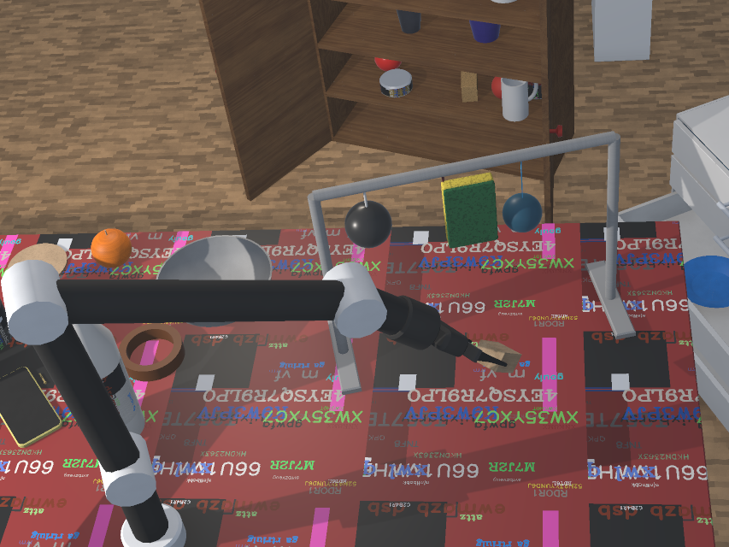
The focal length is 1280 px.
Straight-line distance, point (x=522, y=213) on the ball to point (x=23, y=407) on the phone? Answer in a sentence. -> Measured point to point, point (x=522, y=213) on the ball and point (x=23, y=407) on the phone are 82 centimeters apart.
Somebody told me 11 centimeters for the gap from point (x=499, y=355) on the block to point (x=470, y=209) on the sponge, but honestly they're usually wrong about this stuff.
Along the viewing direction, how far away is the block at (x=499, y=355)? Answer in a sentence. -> Relative to the camera, the block at (x=499, y=355) sits at a depth of 170 centimeters.
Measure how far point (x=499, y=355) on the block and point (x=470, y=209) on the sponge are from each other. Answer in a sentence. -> The vector from point (x=499, y=355) on the block to point (x=470, y=209) on the sponge has a length of 22 centimeters.
